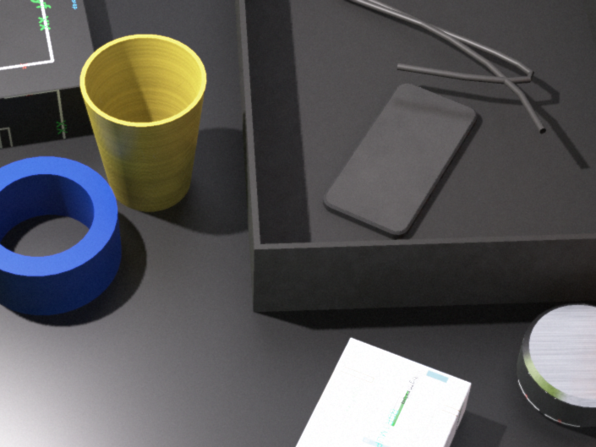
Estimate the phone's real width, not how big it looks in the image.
Approximately 71 mm.
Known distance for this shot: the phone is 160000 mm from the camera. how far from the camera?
I think there's been a mix-up: it looks like 1174 mm, not 160000 mm.
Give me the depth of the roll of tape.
1134 mm.
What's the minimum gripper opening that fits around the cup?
80 mm or so.
